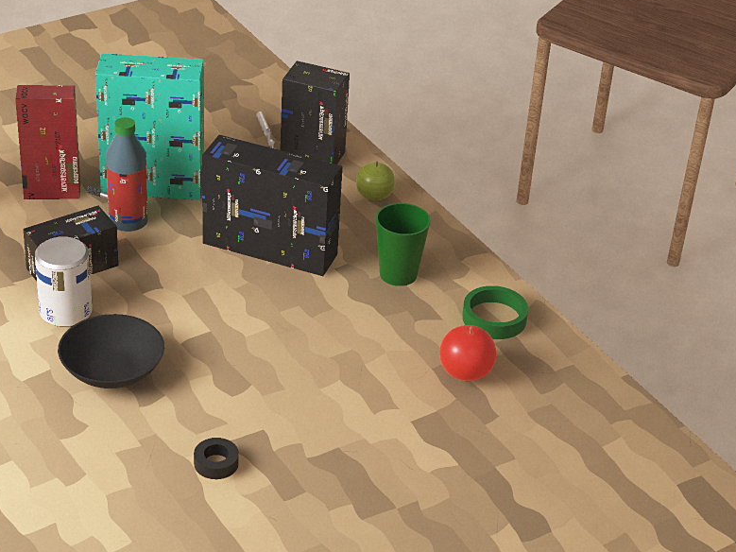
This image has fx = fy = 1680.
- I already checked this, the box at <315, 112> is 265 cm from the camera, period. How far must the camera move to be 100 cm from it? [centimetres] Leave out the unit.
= 165
